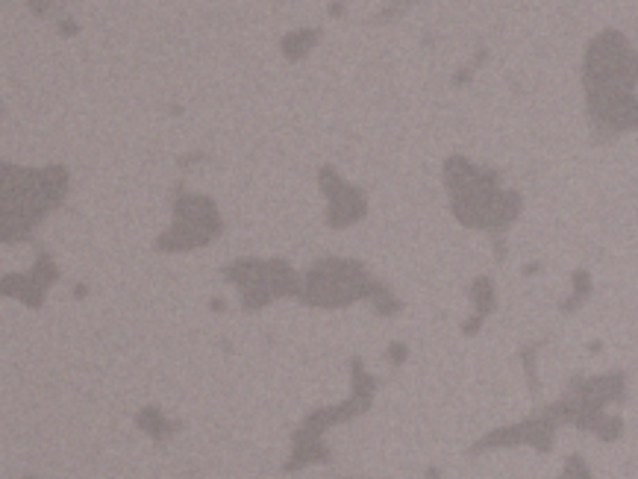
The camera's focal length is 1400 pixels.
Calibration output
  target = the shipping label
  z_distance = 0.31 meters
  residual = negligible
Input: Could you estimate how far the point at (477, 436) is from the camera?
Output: Approximately 0.108 meters.
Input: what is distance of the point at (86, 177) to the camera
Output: Approximately 0.099 meters.
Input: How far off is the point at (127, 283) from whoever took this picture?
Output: Approximately 0.102 meters.
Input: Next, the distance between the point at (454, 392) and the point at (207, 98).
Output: Approximately 0.029 meters.
